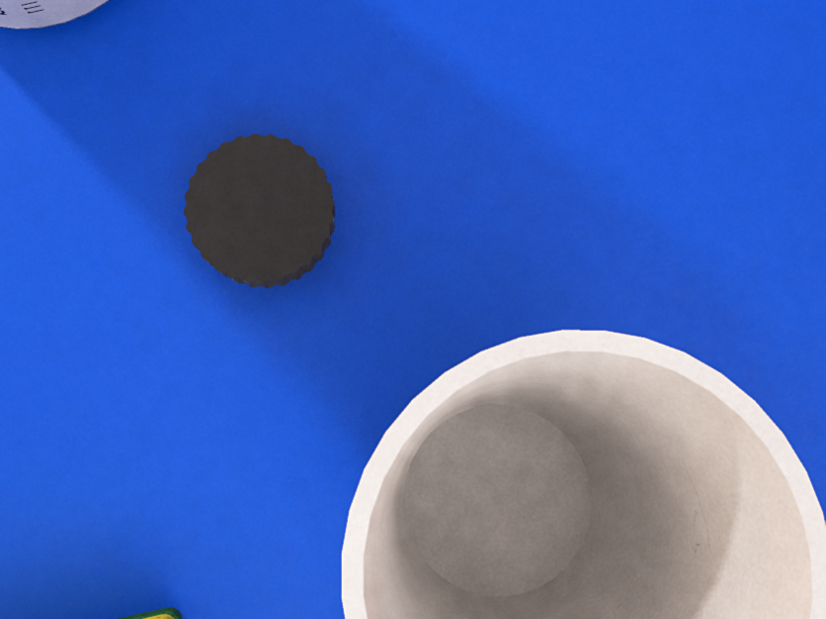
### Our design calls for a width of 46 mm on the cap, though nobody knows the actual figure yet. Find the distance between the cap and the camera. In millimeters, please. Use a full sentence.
The cap is at a depth of 225 mm.

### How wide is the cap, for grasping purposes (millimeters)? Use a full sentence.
The physical width of the cap comes out to 33 mm.

